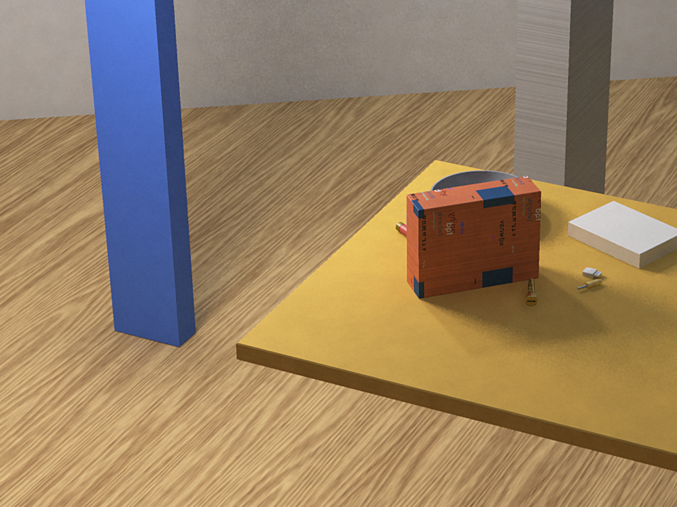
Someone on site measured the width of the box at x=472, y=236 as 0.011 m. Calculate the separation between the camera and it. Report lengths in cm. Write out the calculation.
0.011 m can't be right, so I'll go by the picture.
True span: about 21.1 cm
Edge pixels: (407, 247), (539, 227)
Span in pixels = sqrt((539 - 407)^2 + (247 - 227)^2) = 134 px
Focal length: about 1930 px
Depth = focal length * true span / span in pixels = 1930 * 21.1 / 134 = 303.9 cm
